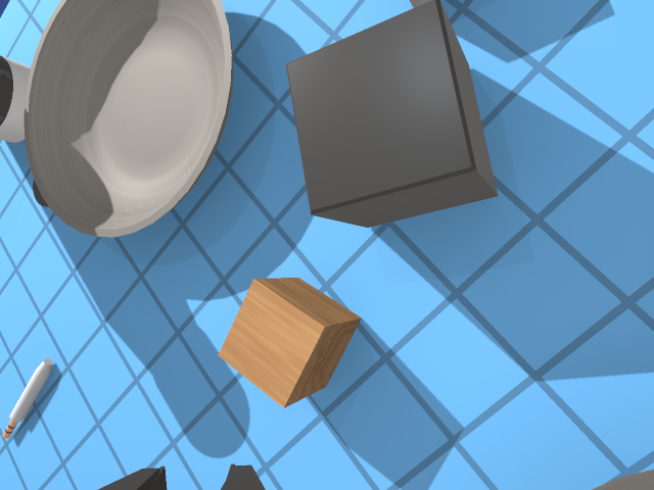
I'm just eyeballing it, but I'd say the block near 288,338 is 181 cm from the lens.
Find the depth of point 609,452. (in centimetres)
13 cm

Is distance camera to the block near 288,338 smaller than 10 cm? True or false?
false

